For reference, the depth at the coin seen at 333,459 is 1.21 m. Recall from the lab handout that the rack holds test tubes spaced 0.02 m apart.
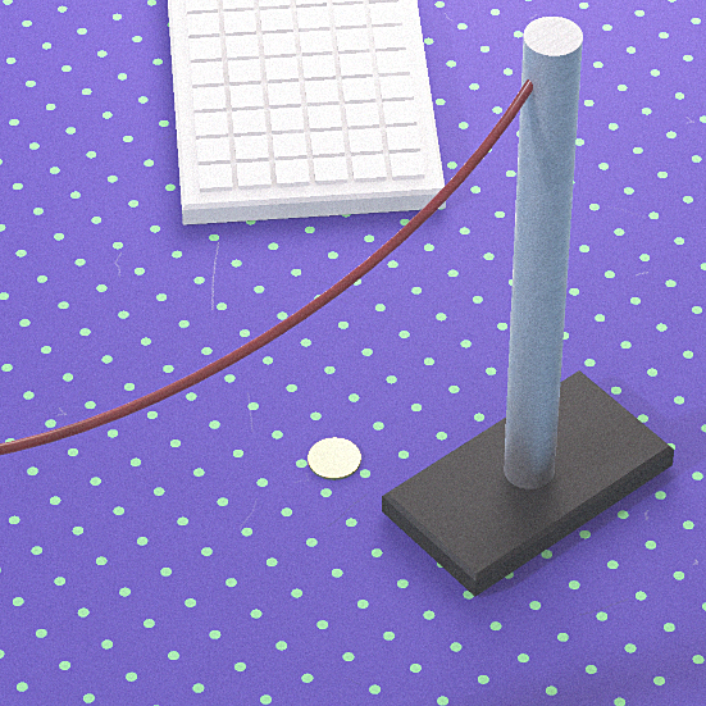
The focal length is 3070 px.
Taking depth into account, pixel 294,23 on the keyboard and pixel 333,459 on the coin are 0.25 m apart.
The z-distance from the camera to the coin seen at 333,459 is 1.21 m.
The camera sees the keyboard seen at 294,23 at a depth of 1.37 m.
